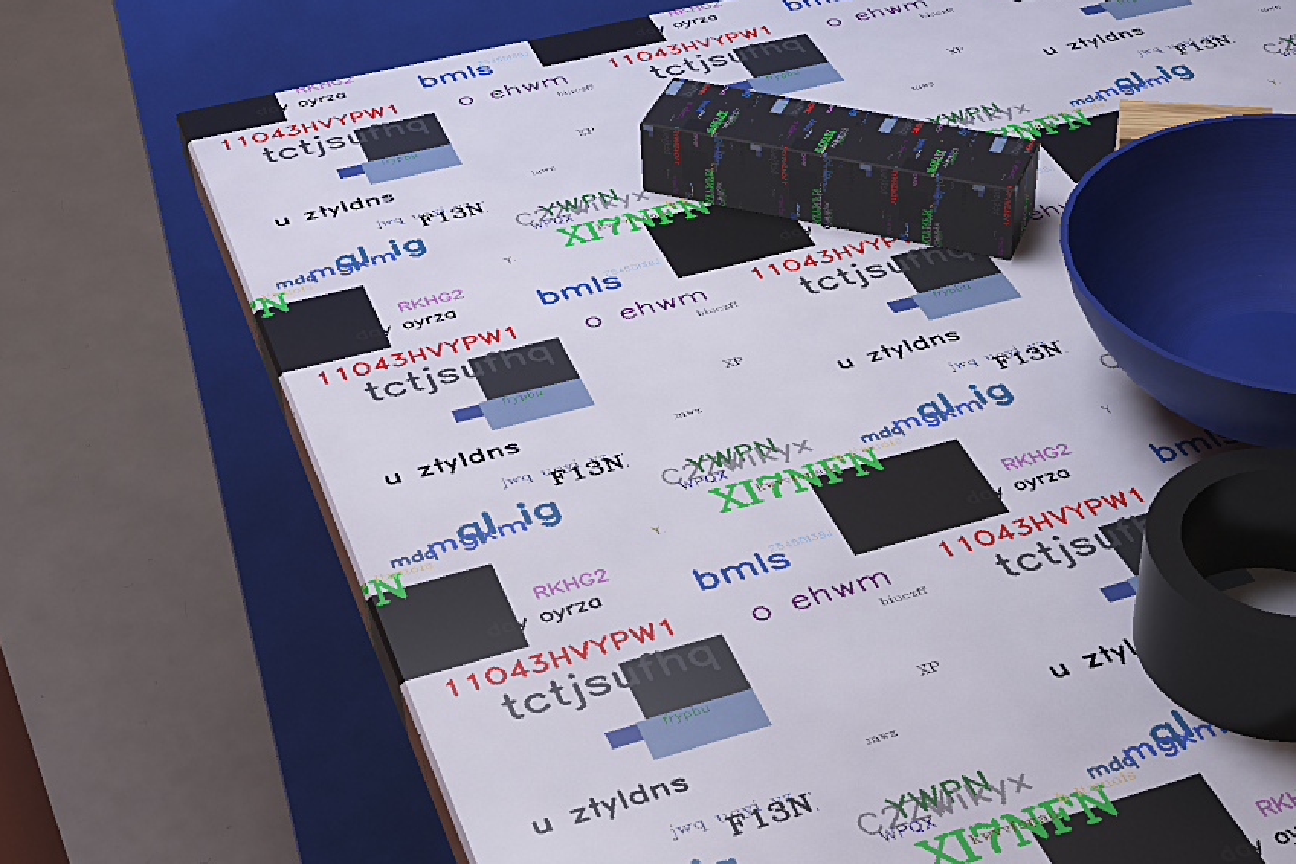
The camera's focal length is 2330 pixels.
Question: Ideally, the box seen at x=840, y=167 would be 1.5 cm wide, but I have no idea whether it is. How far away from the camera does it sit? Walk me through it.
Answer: True size ≈ 5.2 cm
Opposite edges: (826, 224), (848, 109)
Size in the image = sqrt((848 - 826)^2 + (224 - 109)^2) = 117 px
Depth = focal length * true size / size in the image = 2330 * 5.2 / 117 = 103.6 cm
